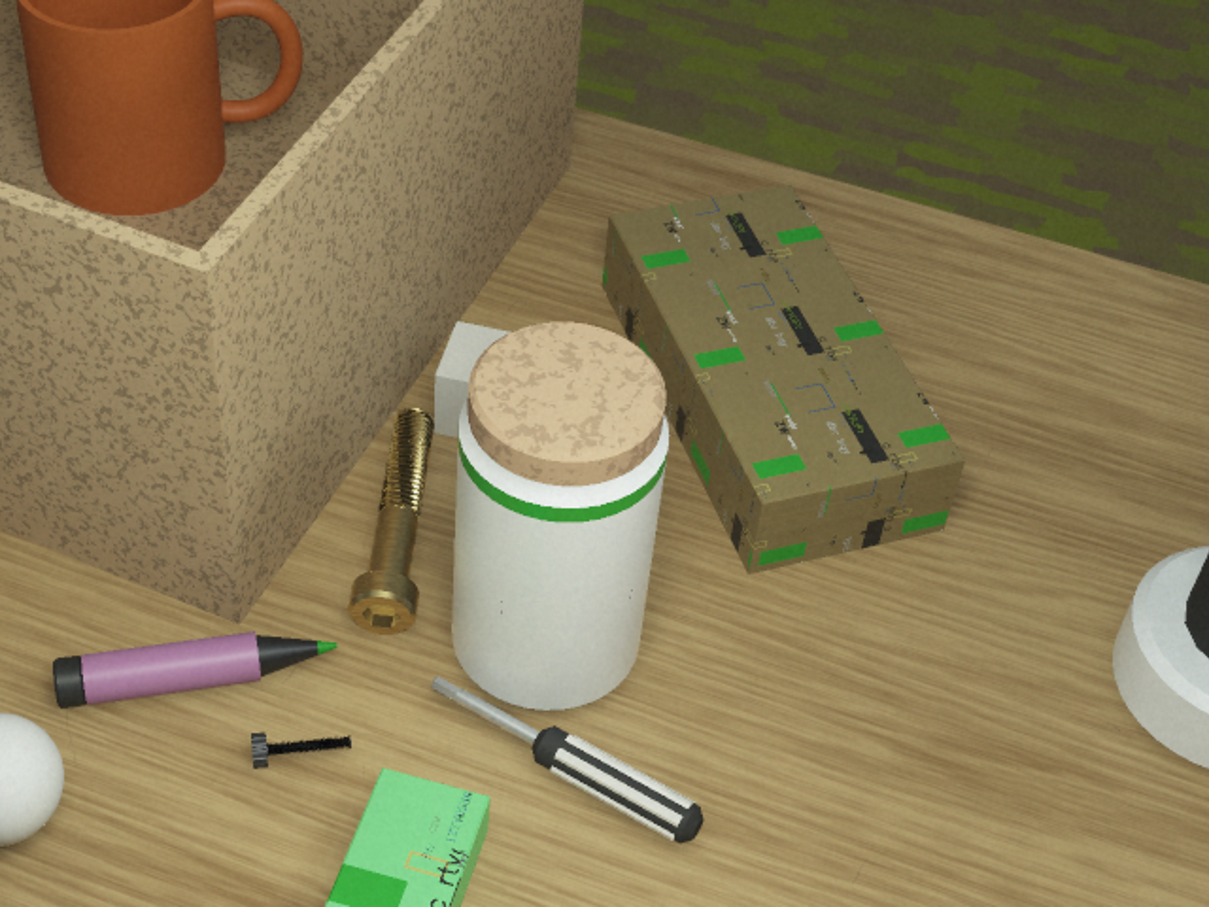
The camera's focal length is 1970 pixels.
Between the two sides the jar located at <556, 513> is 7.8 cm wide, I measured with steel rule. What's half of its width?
3.9 cm
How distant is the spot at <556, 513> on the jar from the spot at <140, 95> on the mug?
37.5 cm
